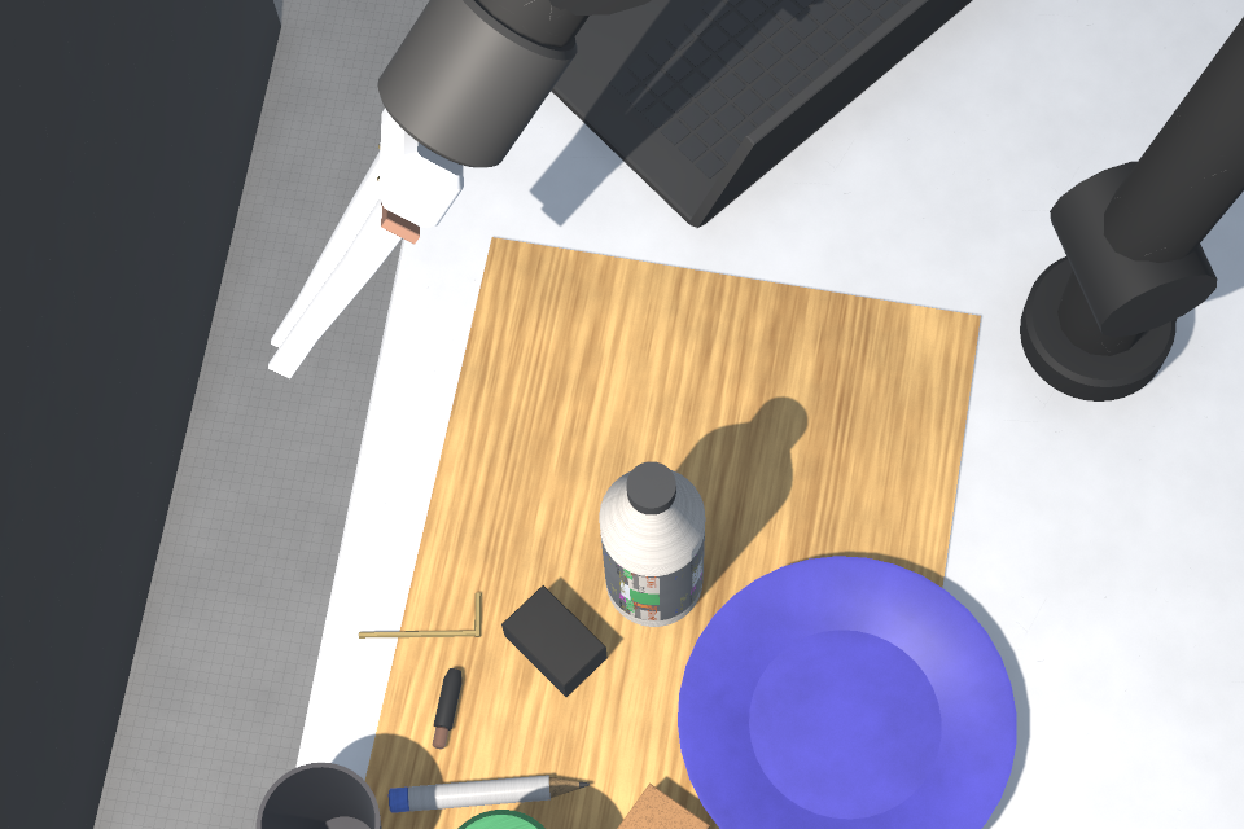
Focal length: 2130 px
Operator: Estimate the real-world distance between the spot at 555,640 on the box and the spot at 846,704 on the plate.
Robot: About 0.7 feet apart.
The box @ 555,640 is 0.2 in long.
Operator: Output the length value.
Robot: About 0.2 feet, going by the photo. Is 0.2 in a typo?
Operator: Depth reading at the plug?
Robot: Approximately 4.7 feet.
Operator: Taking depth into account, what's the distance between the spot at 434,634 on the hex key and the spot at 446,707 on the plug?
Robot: The distance is about 0.2 feet.
